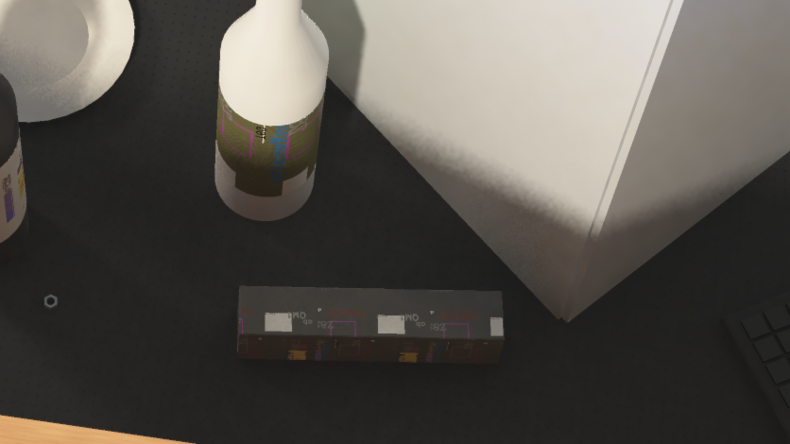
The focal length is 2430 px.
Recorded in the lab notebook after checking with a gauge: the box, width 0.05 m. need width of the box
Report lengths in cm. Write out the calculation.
Actual size ≈ 5.0 cm (given)
Answer: 5.0 cm
